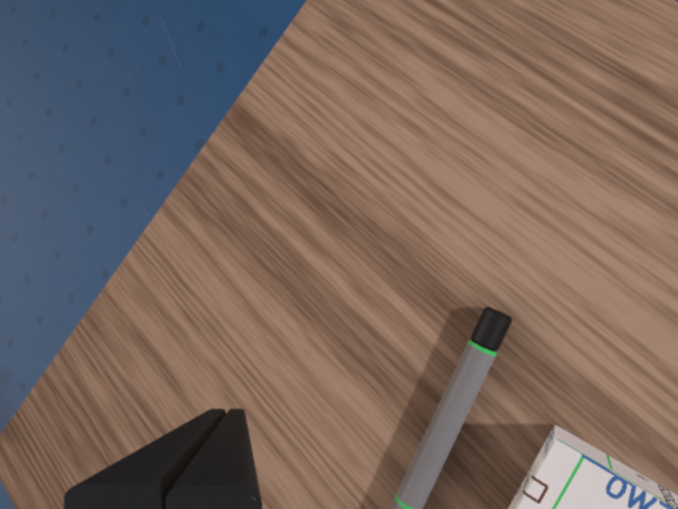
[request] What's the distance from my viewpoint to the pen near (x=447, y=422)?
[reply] About 19.3 cm.
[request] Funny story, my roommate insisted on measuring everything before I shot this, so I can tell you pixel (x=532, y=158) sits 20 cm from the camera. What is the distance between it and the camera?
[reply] 20 cm.
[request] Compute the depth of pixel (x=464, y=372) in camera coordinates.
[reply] About 19.1 cm.
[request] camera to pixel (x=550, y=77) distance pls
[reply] About 20 cm.
